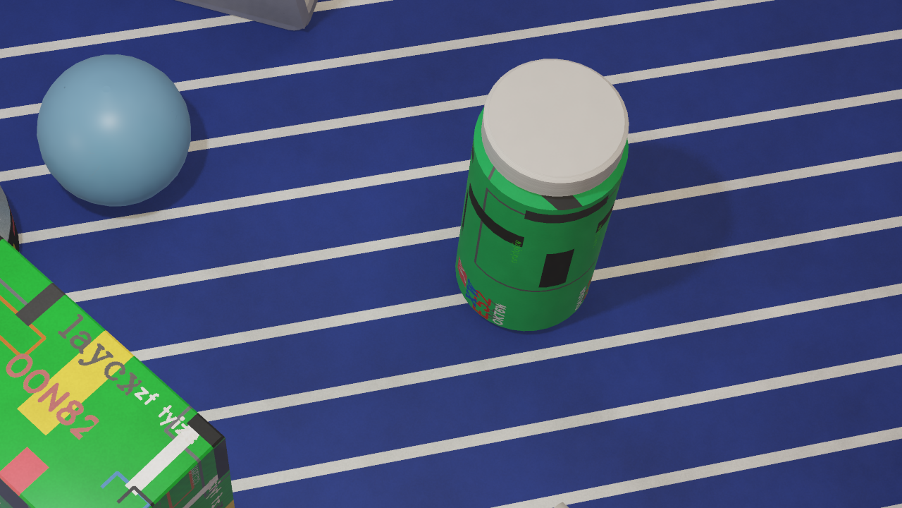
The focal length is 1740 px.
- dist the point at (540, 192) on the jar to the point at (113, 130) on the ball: 20.7 cm
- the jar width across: 6.4 cm
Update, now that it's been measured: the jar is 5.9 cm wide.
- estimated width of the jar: 5.9 cm
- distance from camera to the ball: 73.5 cm
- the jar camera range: 66.4 cm
